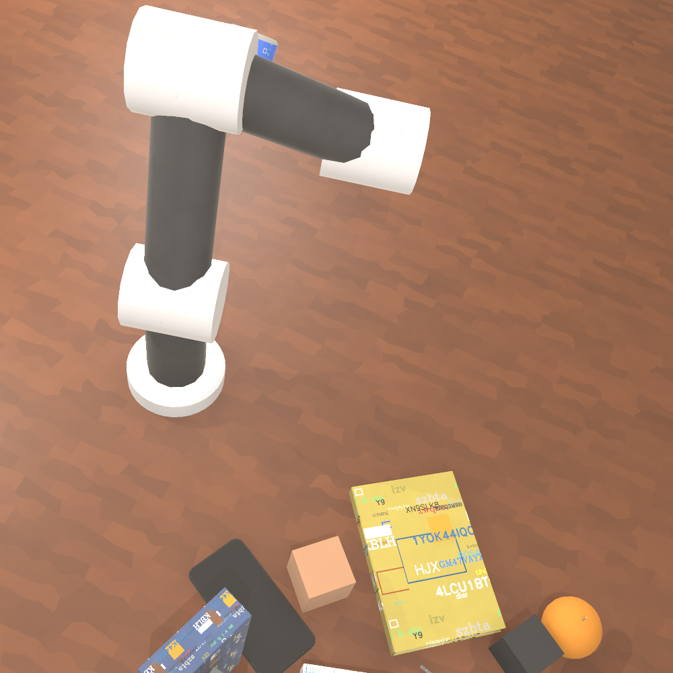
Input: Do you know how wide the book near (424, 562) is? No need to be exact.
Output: 14 cm
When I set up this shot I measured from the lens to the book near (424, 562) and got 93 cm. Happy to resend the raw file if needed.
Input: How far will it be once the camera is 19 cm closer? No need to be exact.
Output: 74 cm
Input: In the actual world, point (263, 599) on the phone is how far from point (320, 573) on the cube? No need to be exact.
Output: 8 cm
